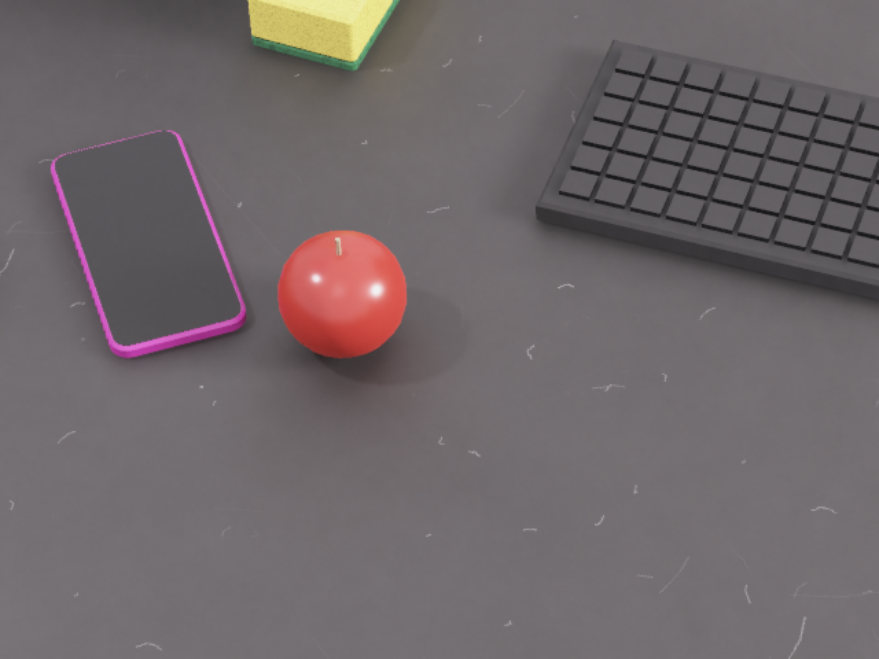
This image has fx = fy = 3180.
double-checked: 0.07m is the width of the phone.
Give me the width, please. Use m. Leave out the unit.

0.07

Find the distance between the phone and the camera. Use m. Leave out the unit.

1.63

